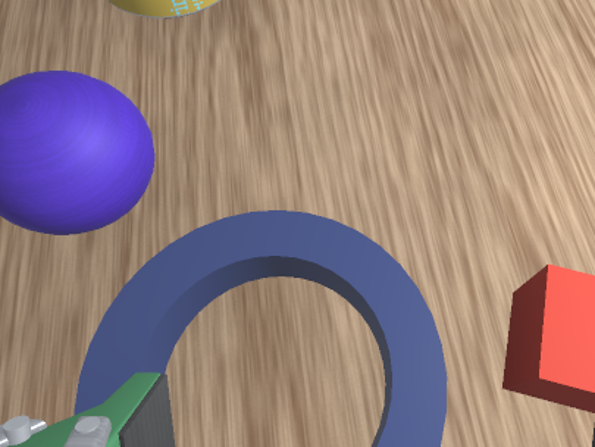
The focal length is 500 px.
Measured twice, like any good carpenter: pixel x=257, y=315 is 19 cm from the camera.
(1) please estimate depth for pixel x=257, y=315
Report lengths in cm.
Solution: 19 cm
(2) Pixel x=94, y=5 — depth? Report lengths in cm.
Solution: 25.6 cm
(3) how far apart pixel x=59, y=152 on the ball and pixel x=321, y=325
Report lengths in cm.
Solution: 10.3 cm
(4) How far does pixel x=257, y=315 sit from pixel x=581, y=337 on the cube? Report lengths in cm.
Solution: 11 cm
